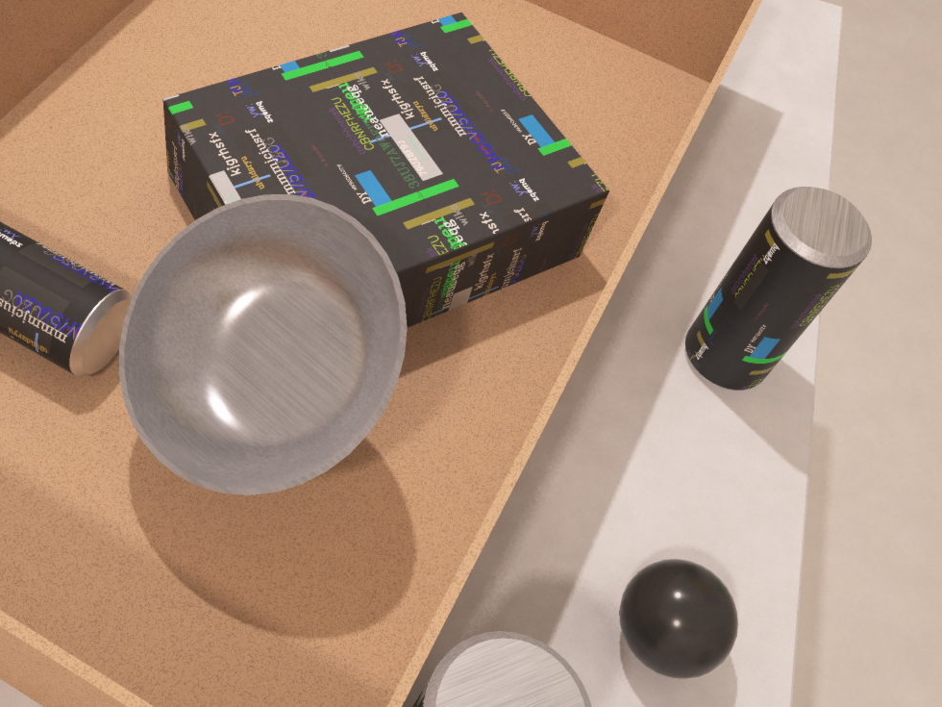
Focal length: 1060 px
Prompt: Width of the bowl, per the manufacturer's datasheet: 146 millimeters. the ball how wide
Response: 55 millimeters wide.

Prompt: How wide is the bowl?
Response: 146 millimeters, going by the figure you gave.

